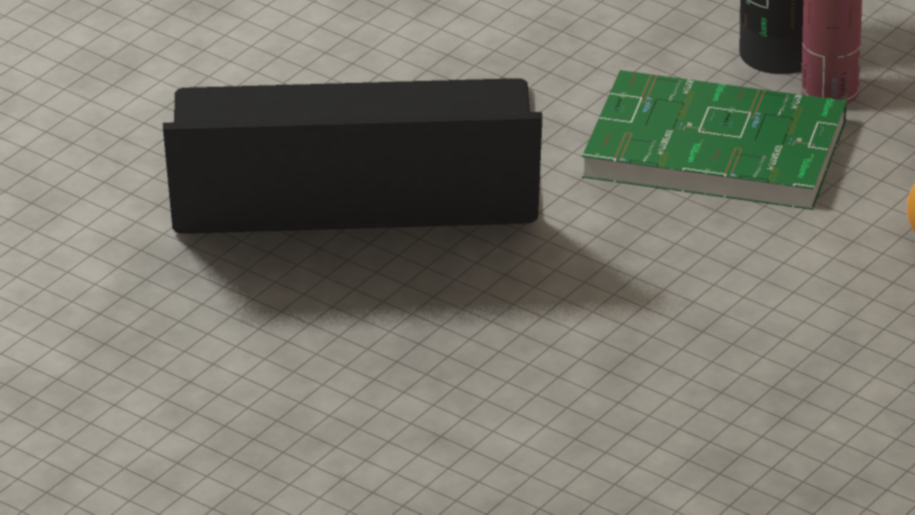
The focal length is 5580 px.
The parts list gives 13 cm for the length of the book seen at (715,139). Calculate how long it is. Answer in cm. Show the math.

Actual span: about 13.0 cm (your figure)
Answer: 13.0 cm
